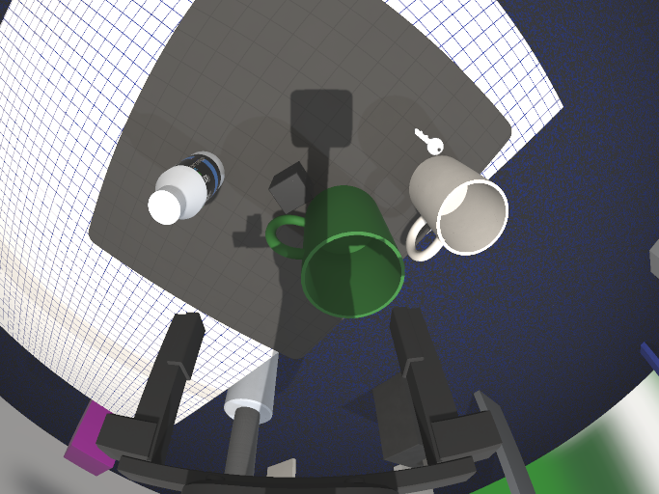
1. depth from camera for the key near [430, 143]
approx. 31 cm
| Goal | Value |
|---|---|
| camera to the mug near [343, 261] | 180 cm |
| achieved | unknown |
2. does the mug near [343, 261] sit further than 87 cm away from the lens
no
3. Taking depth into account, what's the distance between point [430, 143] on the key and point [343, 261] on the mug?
approx. 16 cm
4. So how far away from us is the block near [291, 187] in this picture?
approx. 29 cm
